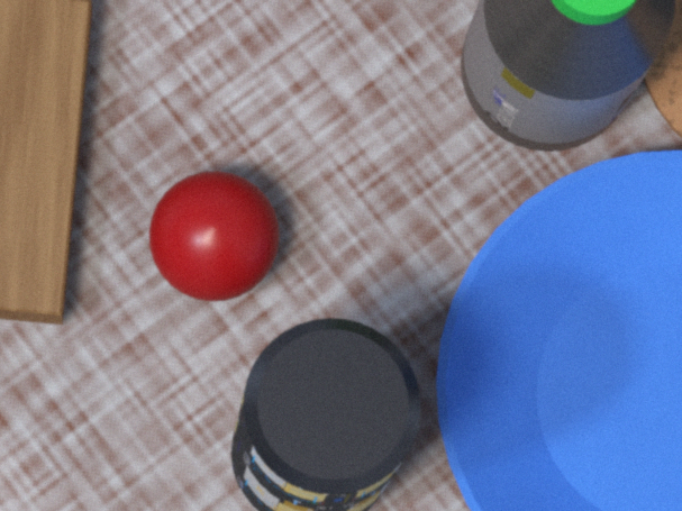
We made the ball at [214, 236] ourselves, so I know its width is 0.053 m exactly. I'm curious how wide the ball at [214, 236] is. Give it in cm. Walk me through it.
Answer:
Actual size = 5.3 cm, as given
So the width is 5.3 cm.
